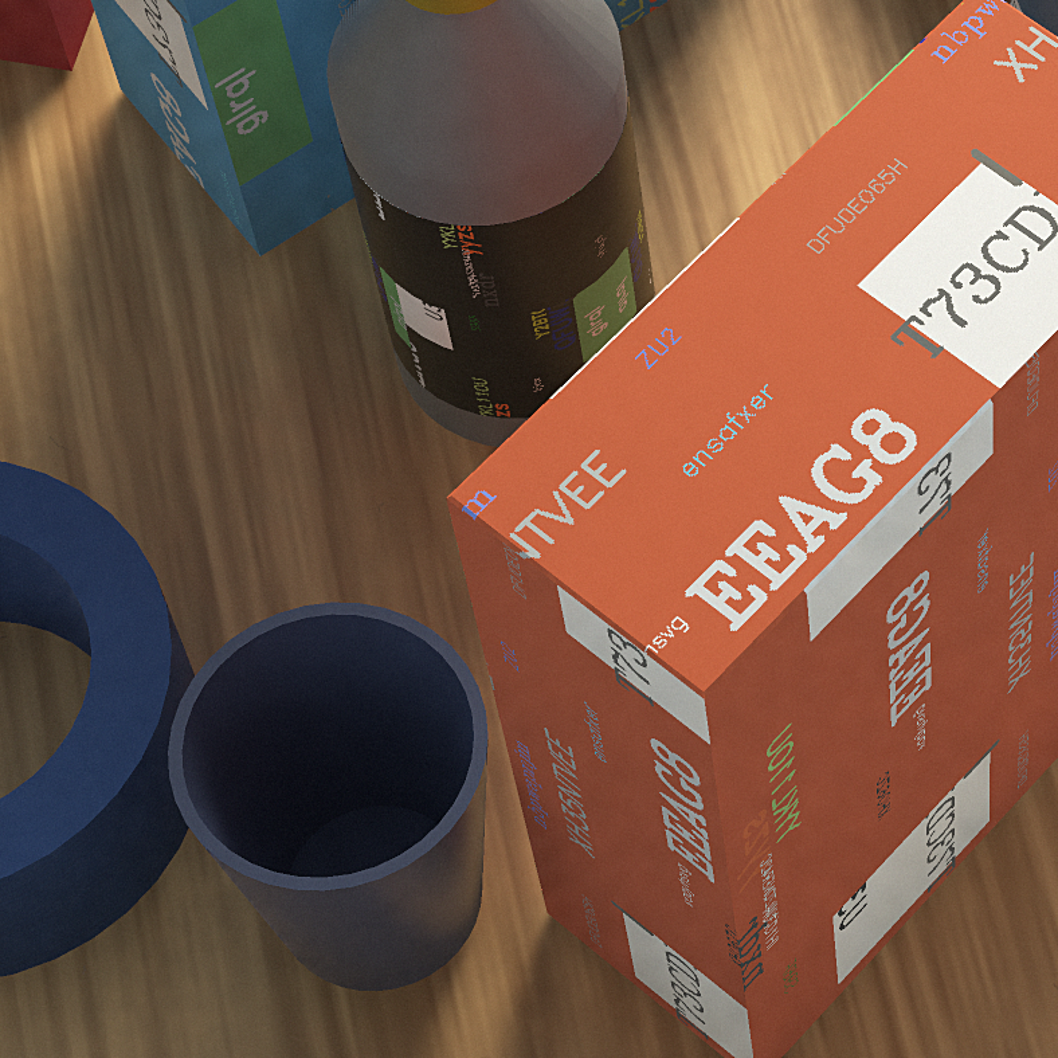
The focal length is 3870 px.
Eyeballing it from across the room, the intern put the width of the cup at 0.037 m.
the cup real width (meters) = 0.066
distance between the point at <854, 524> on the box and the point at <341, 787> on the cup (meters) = 0.224
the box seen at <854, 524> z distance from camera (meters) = 0.719
